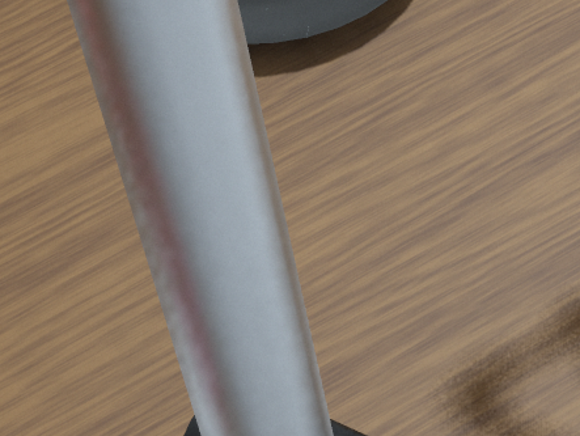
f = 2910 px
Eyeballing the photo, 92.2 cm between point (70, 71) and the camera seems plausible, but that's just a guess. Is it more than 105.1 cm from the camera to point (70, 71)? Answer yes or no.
yes
